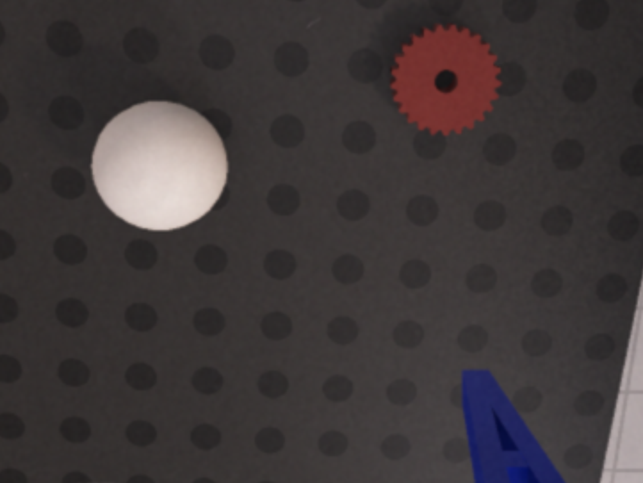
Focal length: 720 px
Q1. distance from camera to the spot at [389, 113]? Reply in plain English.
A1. 13.4 in.

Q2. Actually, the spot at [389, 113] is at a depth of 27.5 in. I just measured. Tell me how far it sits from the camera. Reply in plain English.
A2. Based on your figure, 27.5 in.

